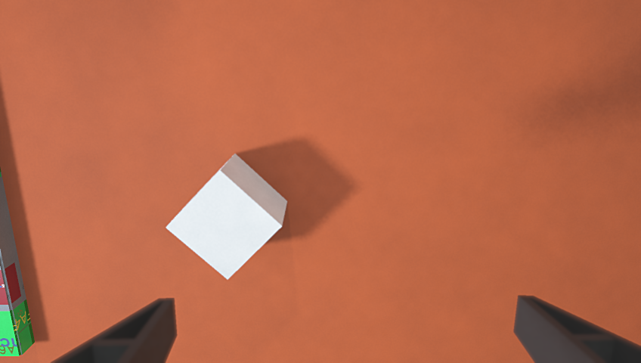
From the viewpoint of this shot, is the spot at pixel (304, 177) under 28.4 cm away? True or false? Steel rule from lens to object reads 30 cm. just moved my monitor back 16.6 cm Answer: False
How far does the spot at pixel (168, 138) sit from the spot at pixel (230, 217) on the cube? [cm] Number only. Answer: 7.7
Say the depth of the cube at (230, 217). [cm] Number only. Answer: 25.7
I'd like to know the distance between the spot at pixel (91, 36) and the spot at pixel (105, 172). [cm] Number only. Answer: 8.7
